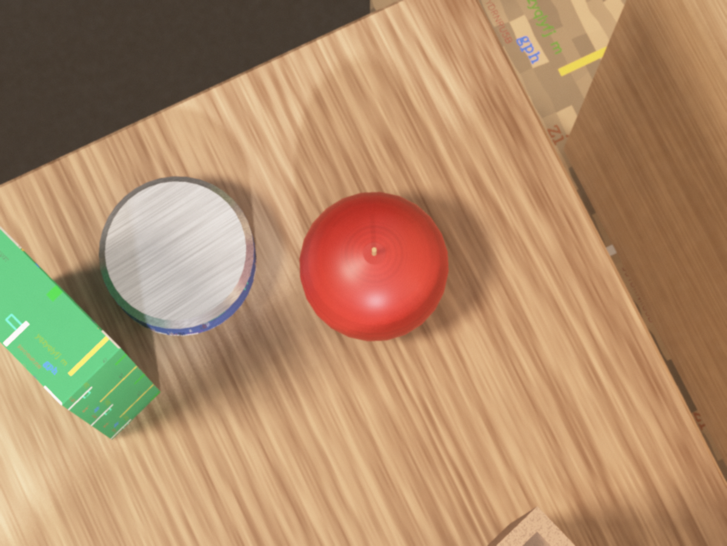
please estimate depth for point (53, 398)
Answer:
Roughly 1052 millimetres.
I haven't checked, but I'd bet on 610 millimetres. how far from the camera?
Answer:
Roughly 1052 millimetres.
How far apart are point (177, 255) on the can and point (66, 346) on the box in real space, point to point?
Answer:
Looks like 162 millimetres.
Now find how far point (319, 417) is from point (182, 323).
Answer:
approx 94 millimetres
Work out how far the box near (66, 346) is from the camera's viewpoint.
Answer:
Estimated at 879 millimetres.
